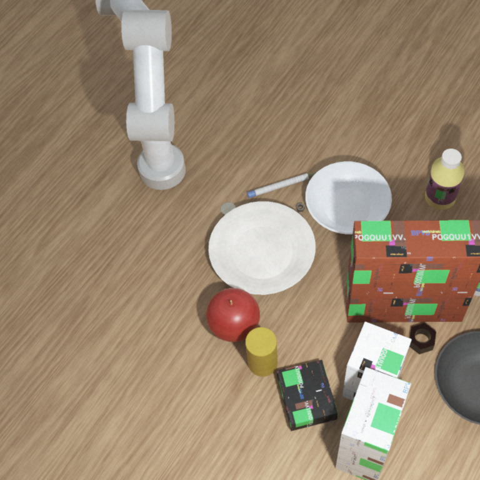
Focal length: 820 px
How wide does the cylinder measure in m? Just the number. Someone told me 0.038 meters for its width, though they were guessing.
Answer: 0.044
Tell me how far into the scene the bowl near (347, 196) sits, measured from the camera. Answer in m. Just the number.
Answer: 1.376
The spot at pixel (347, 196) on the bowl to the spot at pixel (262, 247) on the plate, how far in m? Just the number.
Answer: 0.174
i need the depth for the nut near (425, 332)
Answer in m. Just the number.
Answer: 1.244
